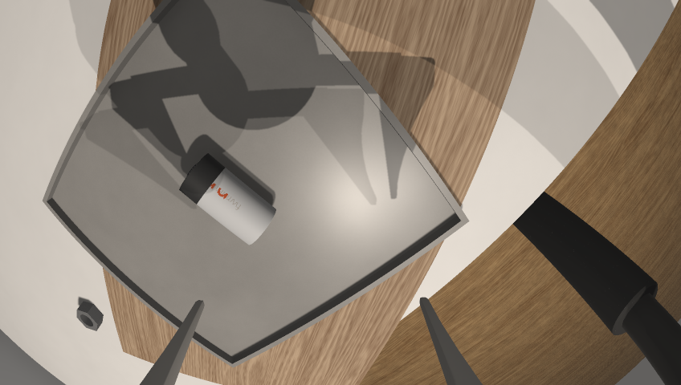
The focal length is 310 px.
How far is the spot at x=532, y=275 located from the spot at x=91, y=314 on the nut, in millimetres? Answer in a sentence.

Measured in 3D, the distance from the spot at x=91, y=314 on the nut to the spot at x=532, y=275 is 1515 mm.

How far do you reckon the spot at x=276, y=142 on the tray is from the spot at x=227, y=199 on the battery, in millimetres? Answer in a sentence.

The straight-line distance between the spot at x=276, y=142 on the tray and the spot at x=227, y=199 on the battery is 41 mm.

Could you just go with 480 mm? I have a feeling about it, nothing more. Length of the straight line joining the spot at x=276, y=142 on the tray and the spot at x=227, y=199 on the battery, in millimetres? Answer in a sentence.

The 3D distance between the spot at x=276, y=142 on the tray and the spot at x=227, y=199 on the battery comes to 41 mm.

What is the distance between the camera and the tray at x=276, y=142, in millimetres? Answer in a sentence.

The z-distance from the camera to the tray at x=276, y=142 is 166 mm.

